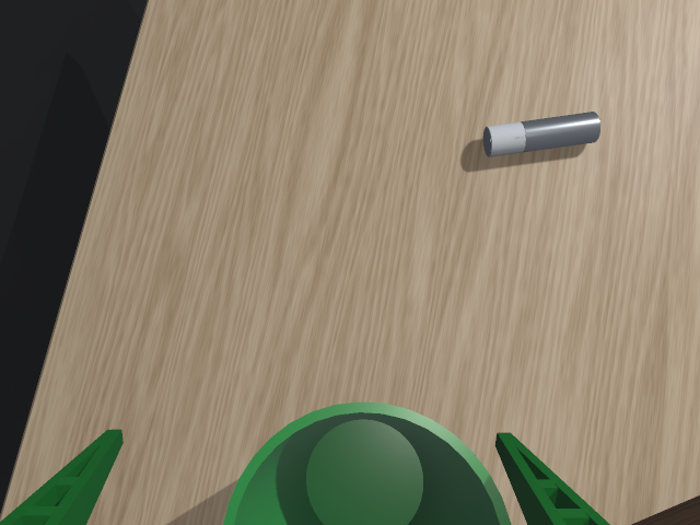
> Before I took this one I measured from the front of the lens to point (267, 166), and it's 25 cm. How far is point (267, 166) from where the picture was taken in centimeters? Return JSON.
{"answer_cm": 25}
